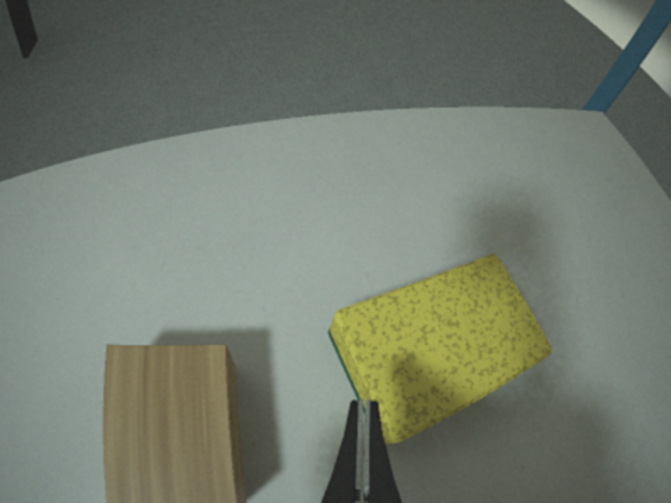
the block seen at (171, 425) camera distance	12.6 centimetres
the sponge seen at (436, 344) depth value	16.8 centimetres
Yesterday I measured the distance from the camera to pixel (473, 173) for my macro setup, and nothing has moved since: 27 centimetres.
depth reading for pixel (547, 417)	18.1 centimetres
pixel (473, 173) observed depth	27 centimetres
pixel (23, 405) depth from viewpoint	14.4 centimetres
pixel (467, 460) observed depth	16.6 centimetres
